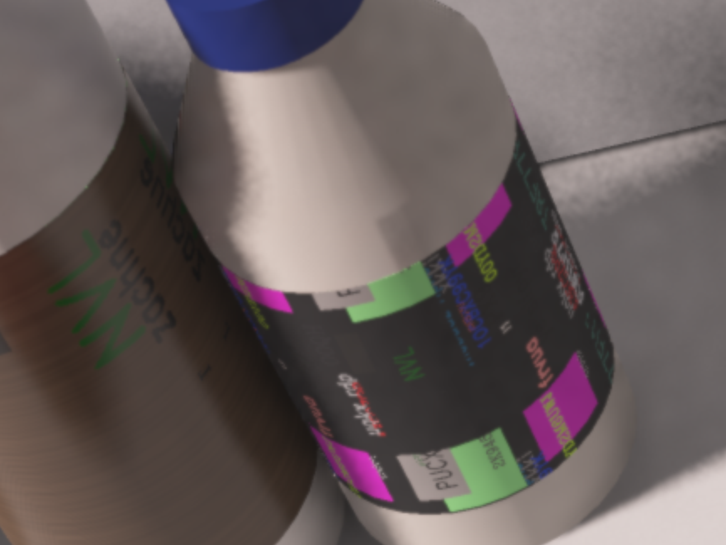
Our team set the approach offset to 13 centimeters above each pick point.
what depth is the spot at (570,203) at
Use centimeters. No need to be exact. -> 55 centimeters.
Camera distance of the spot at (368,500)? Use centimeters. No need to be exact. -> 49 centimeters.
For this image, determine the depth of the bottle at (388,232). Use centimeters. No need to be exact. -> 44 centimeters.
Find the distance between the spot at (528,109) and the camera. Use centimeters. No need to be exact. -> 54 centimeters.
